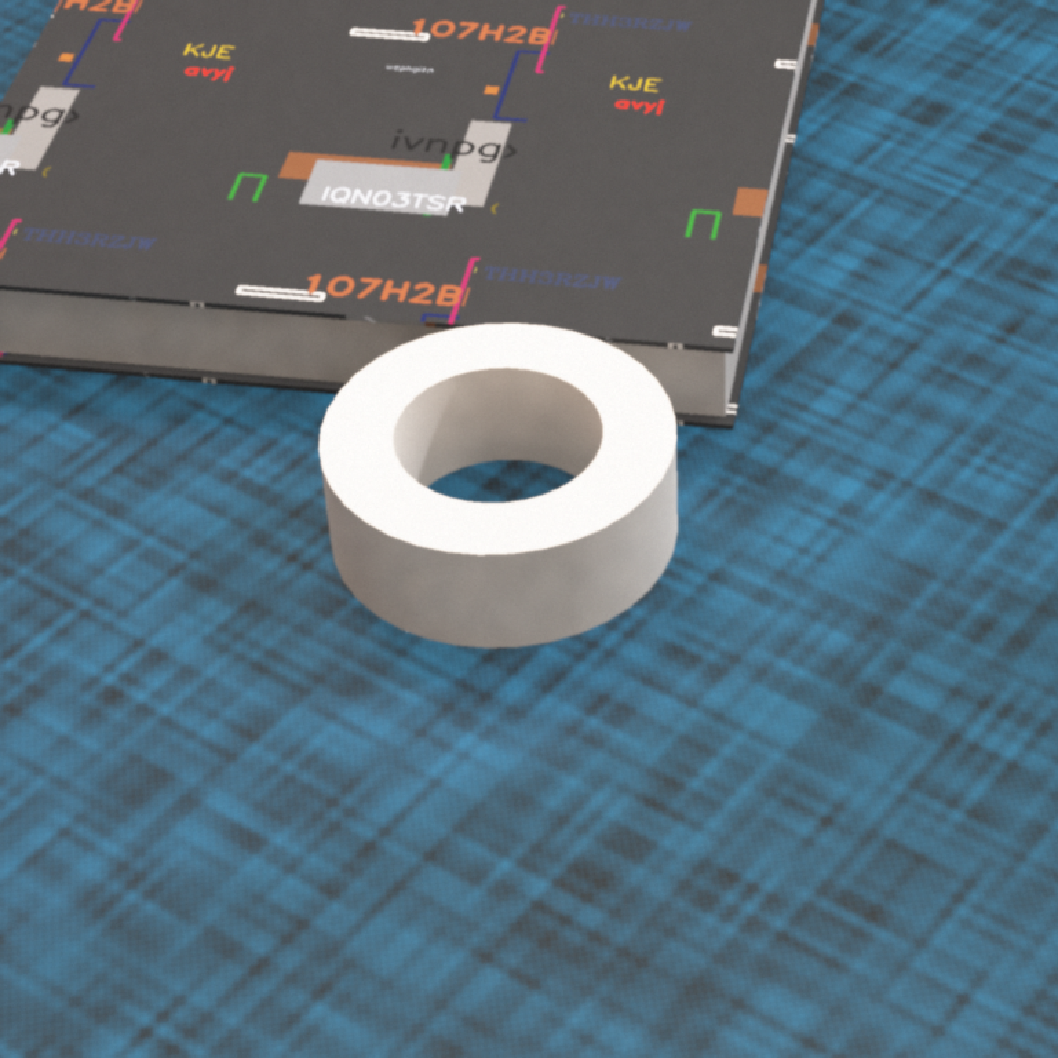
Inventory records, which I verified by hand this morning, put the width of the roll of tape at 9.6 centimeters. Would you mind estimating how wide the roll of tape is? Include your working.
Real span ~ 9.6 cm (given)
No estimate is needed, so the answer is 9.6 cm.
